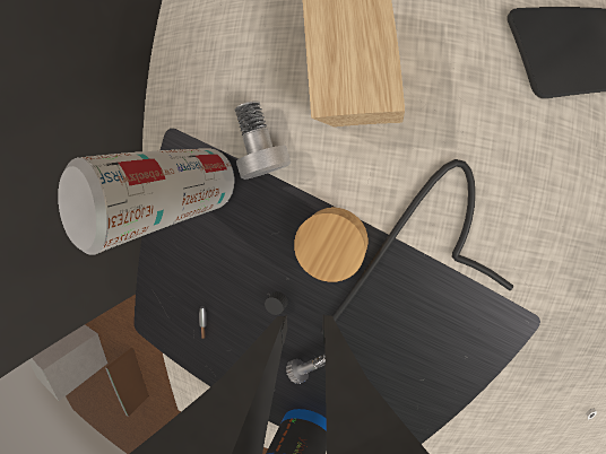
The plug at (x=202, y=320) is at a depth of 0.285 meters.
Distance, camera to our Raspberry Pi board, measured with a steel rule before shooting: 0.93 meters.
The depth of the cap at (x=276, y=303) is 0.244 meters.
